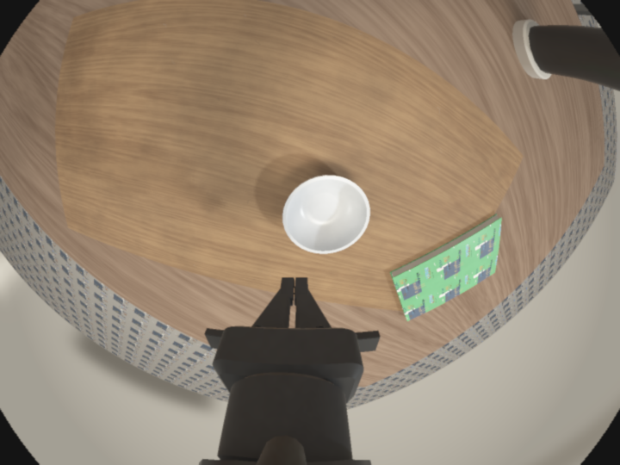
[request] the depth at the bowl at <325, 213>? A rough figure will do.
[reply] 24 cm
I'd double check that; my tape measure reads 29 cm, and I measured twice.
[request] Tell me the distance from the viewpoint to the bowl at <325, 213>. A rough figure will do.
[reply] 29 cm
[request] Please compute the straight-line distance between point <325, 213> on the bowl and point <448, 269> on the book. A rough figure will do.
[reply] 26 cm
